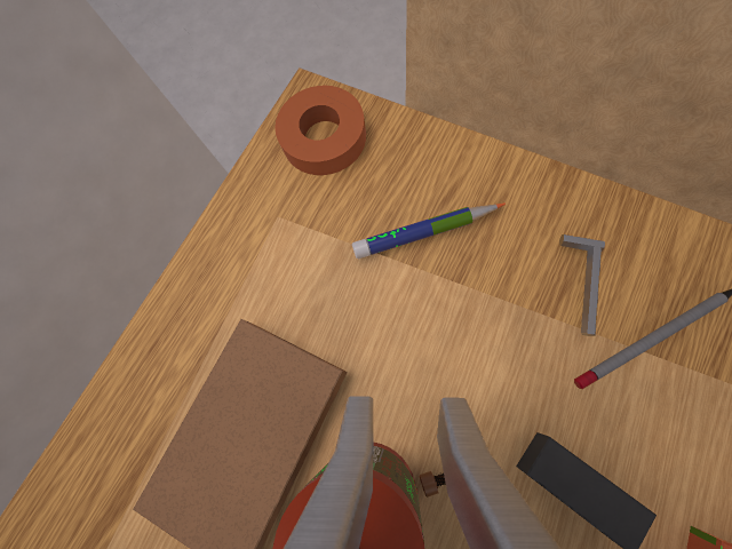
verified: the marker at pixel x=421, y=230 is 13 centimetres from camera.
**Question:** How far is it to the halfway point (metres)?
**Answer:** 0.065 m

